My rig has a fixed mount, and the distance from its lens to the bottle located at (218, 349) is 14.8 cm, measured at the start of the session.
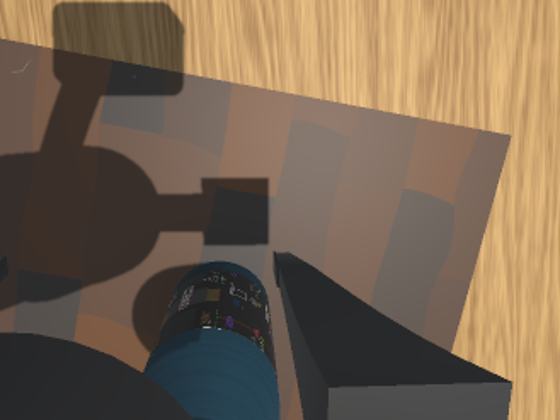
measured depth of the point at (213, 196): 21.9 cm
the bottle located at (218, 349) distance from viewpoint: 14.8 cm
